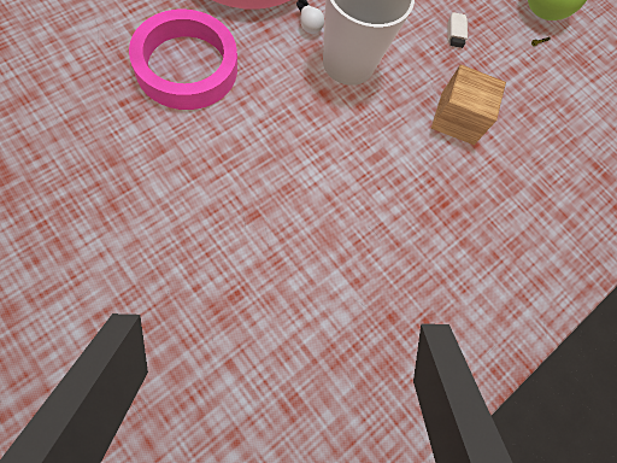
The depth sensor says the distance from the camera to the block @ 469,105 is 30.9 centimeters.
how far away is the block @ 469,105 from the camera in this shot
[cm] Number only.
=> 30.9
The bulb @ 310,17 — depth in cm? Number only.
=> 34
